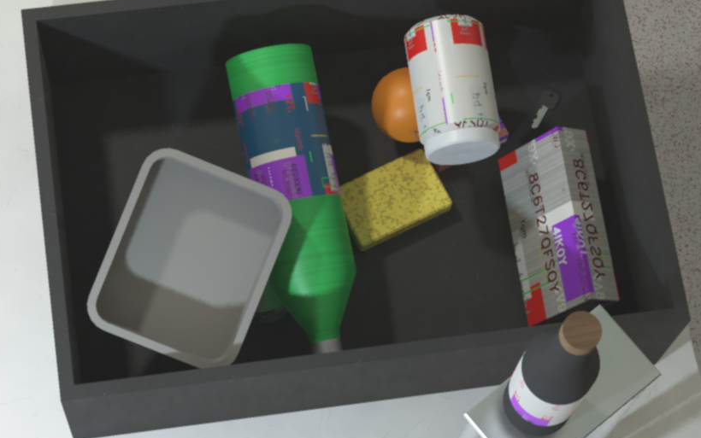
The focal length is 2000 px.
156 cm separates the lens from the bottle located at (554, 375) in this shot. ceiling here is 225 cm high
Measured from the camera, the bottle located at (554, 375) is 156 cm away.
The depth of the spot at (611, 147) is 208 cm.
